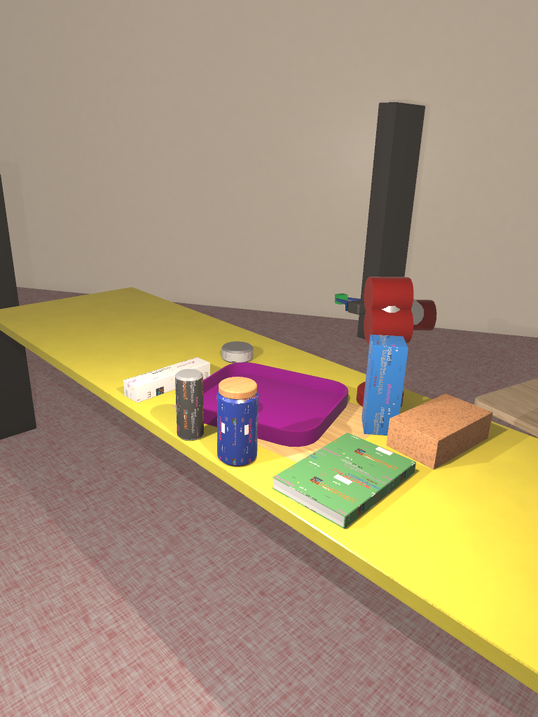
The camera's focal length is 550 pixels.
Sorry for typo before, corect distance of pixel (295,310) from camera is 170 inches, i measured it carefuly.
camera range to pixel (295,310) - 170 inches
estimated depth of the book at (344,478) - 35.6 inches
